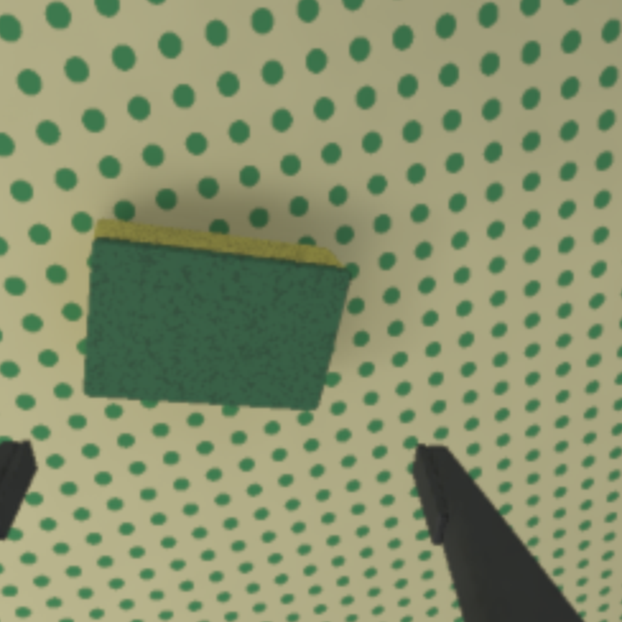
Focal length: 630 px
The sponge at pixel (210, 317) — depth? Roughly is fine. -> 24 centimeters.
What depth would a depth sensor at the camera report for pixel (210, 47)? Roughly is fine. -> 24 centimeters.
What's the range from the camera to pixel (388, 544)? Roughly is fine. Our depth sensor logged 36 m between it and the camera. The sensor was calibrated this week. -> That 36 m doesn't fit this picture. I'd estimate 36 centimeters.
